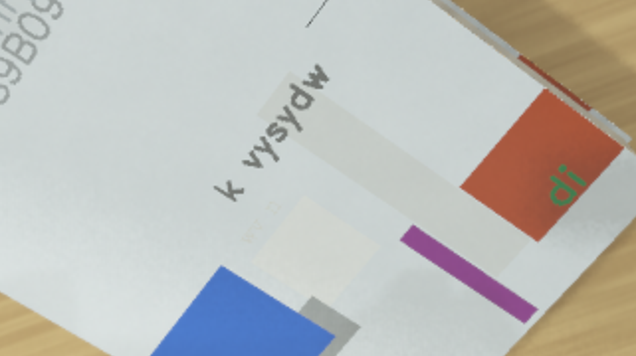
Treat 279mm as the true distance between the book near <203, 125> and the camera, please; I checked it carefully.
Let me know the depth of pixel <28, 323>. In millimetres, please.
It's 355mm away.
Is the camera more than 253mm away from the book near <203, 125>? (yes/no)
yes
